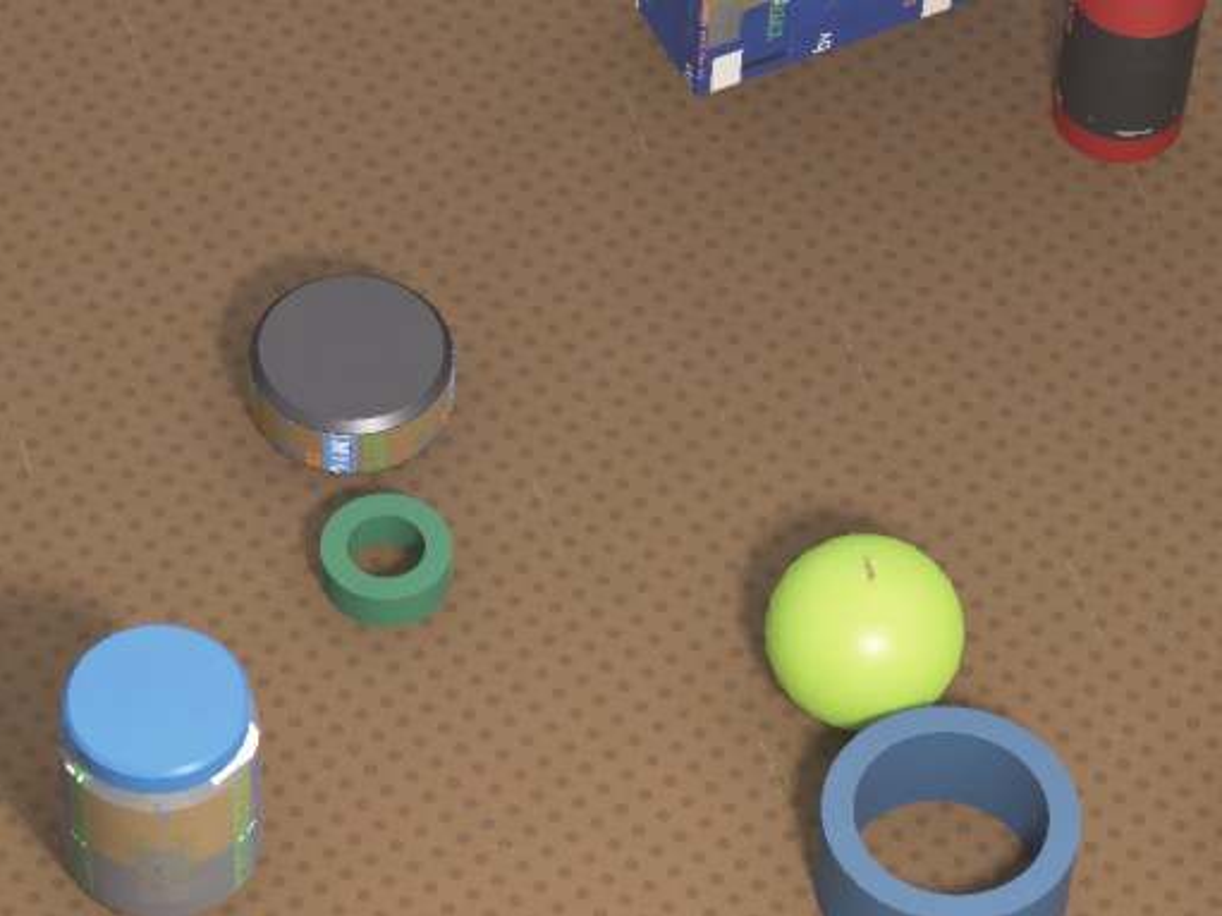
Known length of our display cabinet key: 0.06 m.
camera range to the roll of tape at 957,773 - 2.13 m
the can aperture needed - 0.08 m
